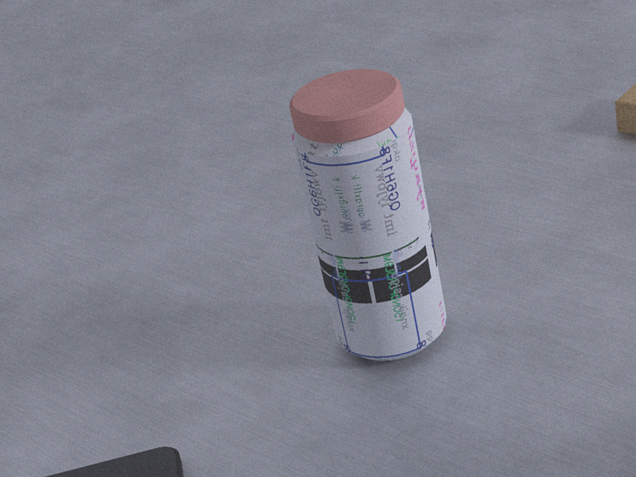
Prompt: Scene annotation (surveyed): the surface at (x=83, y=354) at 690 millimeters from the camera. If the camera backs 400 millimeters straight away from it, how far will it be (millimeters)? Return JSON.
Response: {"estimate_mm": 1090}

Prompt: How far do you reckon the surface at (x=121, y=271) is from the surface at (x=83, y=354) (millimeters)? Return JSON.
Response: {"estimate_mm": 78}

